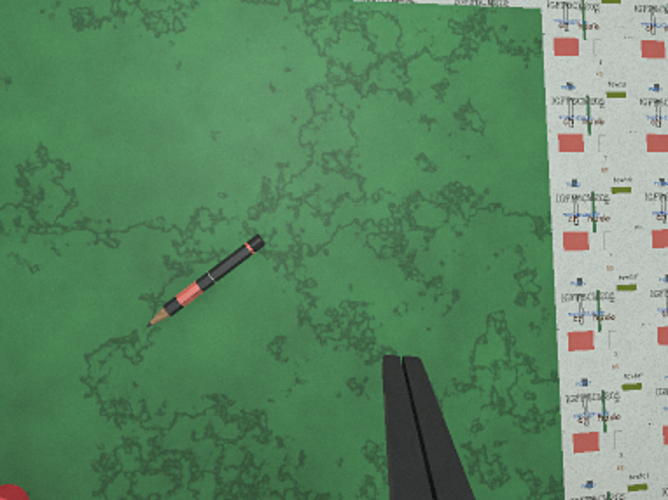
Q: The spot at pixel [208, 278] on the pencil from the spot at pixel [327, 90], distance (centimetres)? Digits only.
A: 17.4
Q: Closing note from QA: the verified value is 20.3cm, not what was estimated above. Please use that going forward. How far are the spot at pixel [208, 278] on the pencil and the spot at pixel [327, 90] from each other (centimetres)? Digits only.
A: 20.3
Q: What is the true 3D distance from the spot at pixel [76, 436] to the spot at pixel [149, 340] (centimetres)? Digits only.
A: 9.8
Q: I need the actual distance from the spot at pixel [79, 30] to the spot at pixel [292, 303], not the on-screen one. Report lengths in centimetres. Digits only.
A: 30.4
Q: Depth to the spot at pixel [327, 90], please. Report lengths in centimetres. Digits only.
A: 41.2
